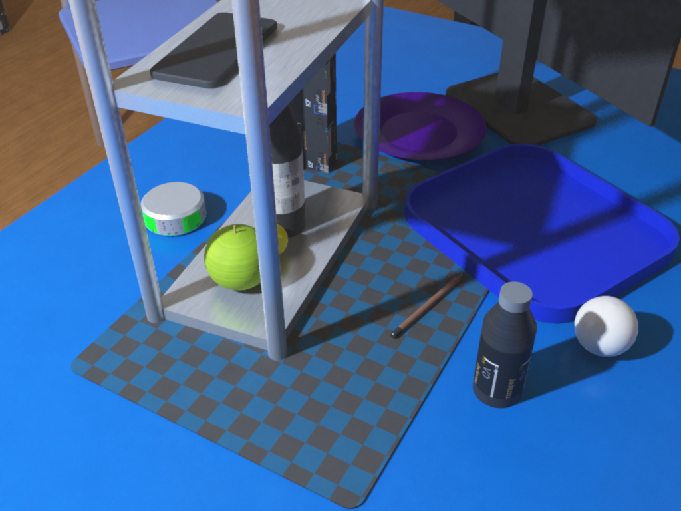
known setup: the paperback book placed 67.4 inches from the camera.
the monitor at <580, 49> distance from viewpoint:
42.8 inches.
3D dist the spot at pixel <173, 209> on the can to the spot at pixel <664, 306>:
24.9 inches.
